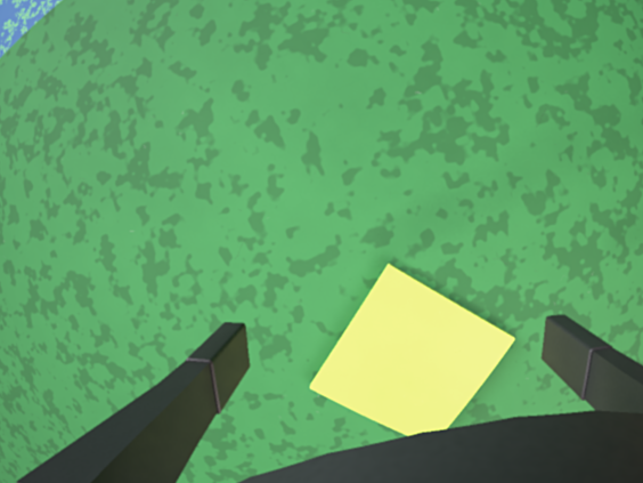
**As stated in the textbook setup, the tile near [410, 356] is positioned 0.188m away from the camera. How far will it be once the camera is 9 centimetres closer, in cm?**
9.8 centimetres

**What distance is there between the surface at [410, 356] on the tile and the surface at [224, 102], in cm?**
15.3 centimetres

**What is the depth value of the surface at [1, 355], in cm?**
22.8 centimetres

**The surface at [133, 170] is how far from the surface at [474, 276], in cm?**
18 centimetres

